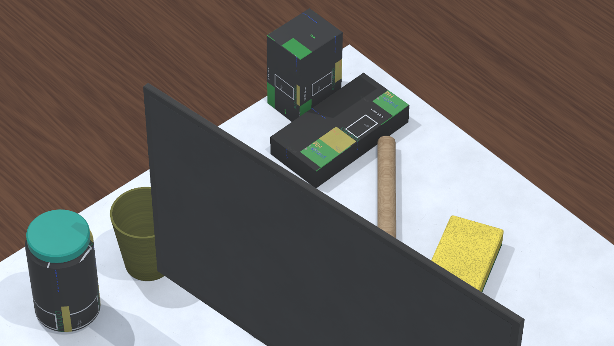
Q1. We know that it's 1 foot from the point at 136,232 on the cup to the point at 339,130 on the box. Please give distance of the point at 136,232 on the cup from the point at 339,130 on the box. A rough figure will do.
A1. From what you told me, 1 foot.

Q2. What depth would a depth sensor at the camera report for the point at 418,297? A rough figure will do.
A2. Depth: 6 feet.

